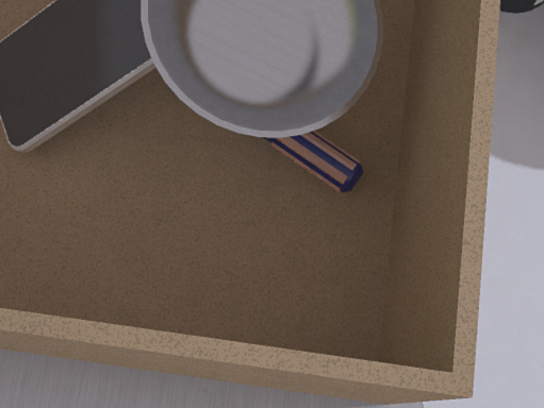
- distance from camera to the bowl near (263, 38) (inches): 15.1
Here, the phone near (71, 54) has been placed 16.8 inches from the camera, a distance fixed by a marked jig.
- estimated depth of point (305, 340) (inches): 16.6
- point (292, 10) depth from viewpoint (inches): 15.7
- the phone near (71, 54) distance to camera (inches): 16.8
